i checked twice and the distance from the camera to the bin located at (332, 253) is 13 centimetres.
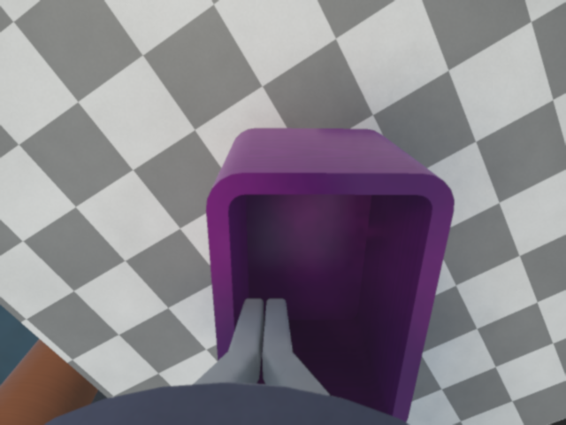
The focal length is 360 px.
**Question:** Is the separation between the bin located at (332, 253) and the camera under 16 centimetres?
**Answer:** Yes

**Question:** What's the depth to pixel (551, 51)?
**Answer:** It's 11 centimetres away.

